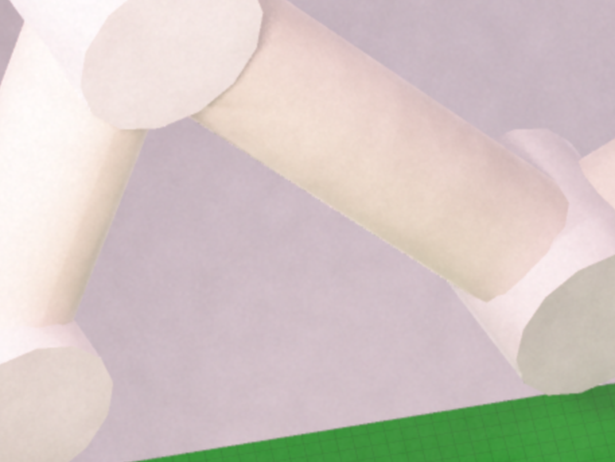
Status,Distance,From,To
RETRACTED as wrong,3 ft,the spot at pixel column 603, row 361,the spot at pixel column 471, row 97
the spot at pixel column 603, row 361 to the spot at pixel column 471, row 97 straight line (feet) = 3.7
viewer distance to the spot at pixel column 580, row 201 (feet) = 8.6
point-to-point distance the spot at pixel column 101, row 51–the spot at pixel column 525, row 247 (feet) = 1
